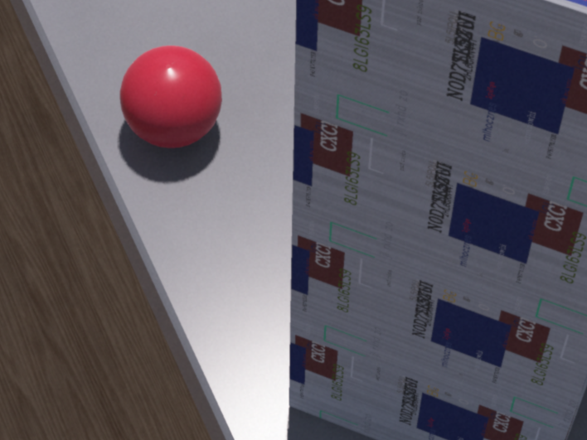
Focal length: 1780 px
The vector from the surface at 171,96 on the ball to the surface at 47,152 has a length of 108.4 cm.
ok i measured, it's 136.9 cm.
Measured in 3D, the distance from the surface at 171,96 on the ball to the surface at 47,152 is 136.9 cm.
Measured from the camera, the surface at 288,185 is 68.5 cm away.
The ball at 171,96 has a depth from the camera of 66.2 cm.
